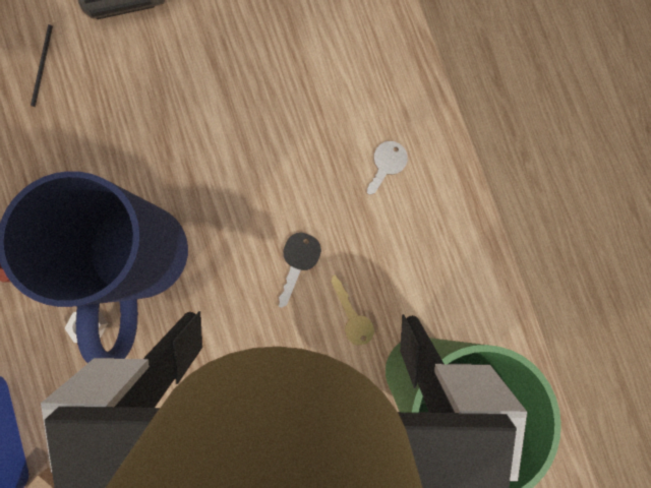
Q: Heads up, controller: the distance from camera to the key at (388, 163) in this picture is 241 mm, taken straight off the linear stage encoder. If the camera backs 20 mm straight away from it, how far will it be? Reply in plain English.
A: That would be 261 mm.
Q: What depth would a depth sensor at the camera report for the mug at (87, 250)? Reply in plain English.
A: The camera is 220 mm from the mug at (87, 250).
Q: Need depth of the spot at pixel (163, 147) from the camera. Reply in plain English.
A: The camera is 236 mm from the spot at pixel (163, 147).
